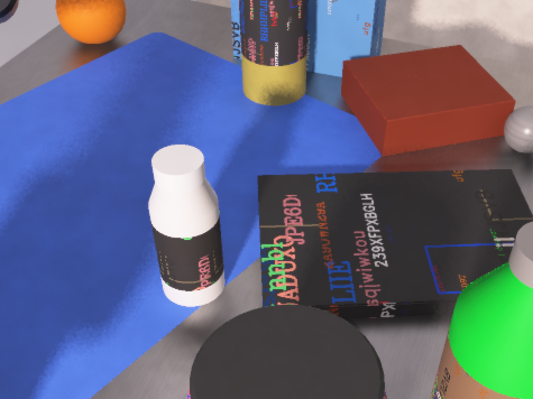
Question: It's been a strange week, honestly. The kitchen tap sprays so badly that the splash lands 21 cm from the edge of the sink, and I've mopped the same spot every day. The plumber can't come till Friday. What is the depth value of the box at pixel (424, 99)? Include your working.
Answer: Real size ≈ 13.4 cm
Endpoints: (351, 110), (504, 89)
Size in pixels = √((504 − 351)² + (110 − 89)²) = 154 px
Focal length ≈ 690 px
Distance = focal length × real size / size in pixels = 690 × 13.4 / 154 = 60.0 cm
